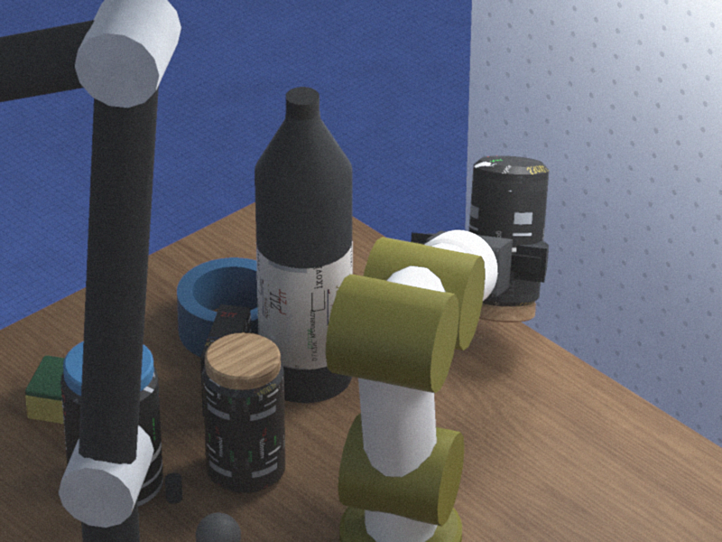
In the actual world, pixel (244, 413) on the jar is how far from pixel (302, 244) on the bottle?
~0.17 metres
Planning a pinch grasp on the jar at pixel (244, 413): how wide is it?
~0.07 metres
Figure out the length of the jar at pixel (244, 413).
~0.14 metres
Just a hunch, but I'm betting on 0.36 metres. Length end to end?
~0.14 metres
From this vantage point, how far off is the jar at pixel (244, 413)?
~2.38 metres
